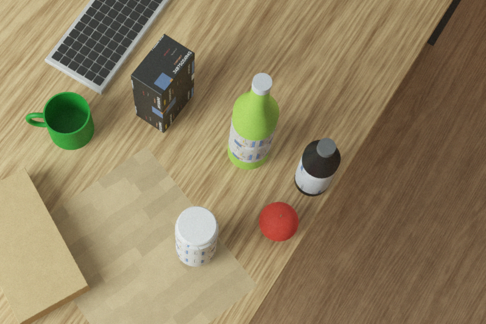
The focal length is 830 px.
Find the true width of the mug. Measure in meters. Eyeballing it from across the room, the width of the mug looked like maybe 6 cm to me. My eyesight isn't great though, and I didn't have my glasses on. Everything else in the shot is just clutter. 0.1
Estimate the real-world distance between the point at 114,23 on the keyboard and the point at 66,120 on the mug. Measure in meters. 0.22
